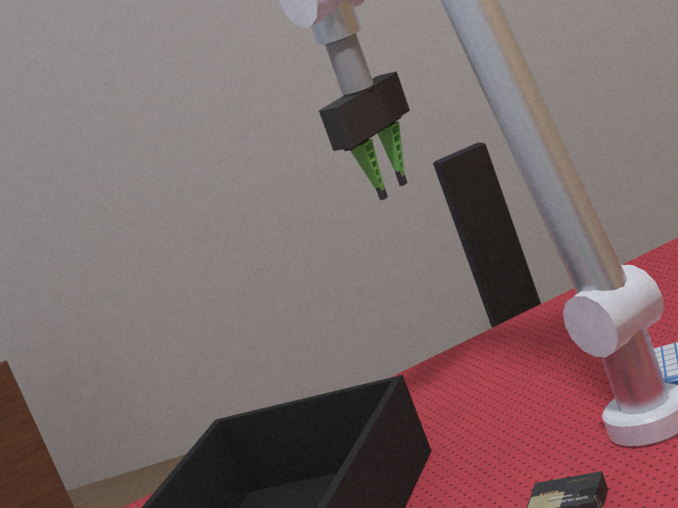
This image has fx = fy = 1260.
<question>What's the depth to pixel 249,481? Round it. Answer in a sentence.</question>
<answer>Measured from the camera, pixel 249,481 is 1.9 metres away.</answer>
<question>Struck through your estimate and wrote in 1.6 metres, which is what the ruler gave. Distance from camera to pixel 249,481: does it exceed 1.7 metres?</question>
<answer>no</answer>
